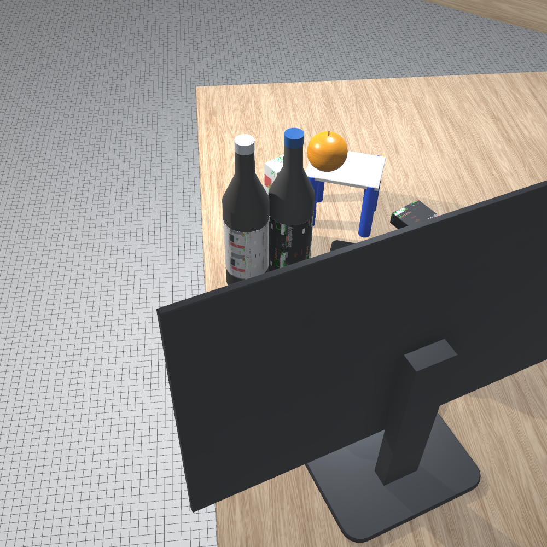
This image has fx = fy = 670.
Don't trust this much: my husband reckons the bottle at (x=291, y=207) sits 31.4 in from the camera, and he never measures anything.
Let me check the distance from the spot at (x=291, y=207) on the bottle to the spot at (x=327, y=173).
7.8 in
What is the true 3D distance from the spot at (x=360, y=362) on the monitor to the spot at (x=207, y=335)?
8.5 in
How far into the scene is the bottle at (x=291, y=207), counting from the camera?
41.9 in
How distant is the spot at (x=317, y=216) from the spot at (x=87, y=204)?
50.4 in
